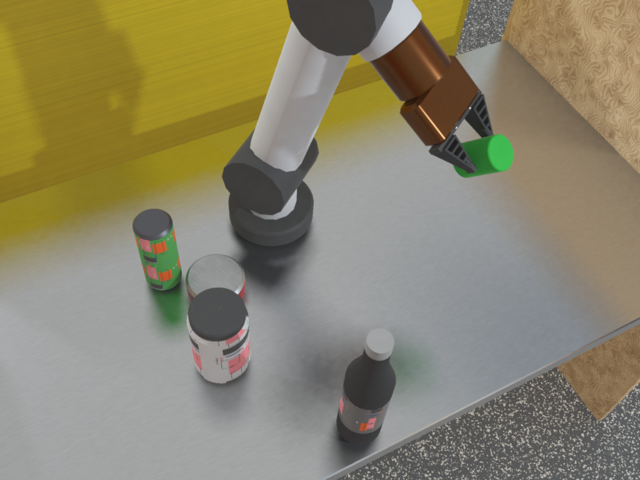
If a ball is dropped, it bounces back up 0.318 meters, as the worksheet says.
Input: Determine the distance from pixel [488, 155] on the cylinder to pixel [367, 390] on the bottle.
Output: Roughly 0.3 meters
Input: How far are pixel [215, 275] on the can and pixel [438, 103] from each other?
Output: Roughly 0.421 meters
